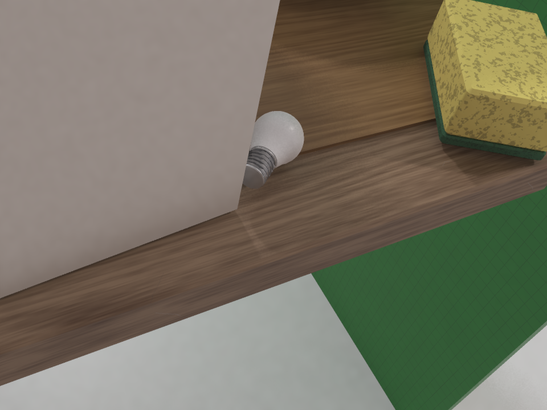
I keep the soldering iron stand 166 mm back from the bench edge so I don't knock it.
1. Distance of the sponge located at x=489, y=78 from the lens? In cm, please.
29.3 centimeters.
